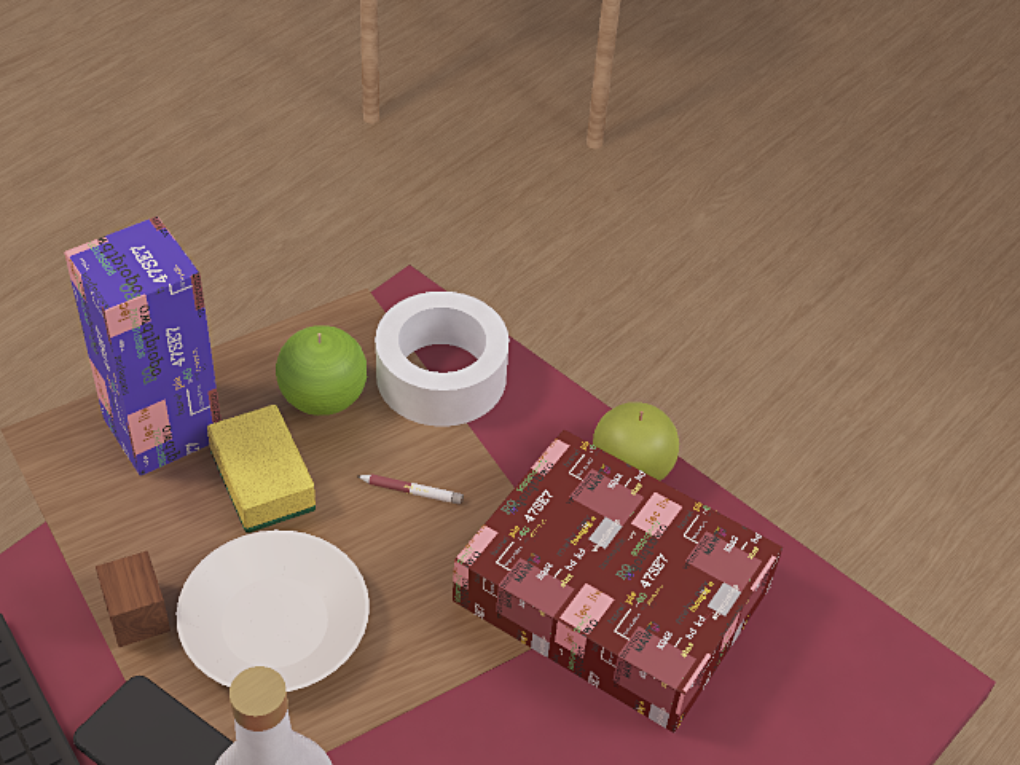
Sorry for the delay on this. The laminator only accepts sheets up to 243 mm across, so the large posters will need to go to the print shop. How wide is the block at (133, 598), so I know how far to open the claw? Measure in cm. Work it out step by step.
Depth ≈ 116.0 cm
Edge pixels: (108, 606), (159, 590)
Size in pixels = √((159 - 108)² + (606 - 590)²) = 53 px
Focal length ≈ 1560 px
Physical size = depth × size in pixels / focal length = 116.0 × 53 / 1560 = 3.9 cm
